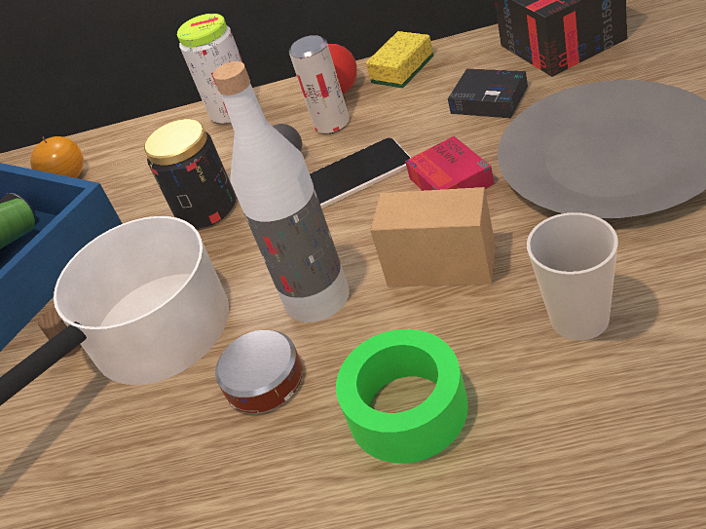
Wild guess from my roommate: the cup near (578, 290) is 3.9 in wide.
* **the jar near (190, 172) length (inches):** 5.5
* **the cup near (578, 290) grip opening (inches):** 2.7
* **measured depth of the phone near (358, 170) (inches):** 42.3
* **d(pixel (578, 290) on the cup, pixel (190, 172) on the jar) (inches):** 19.7
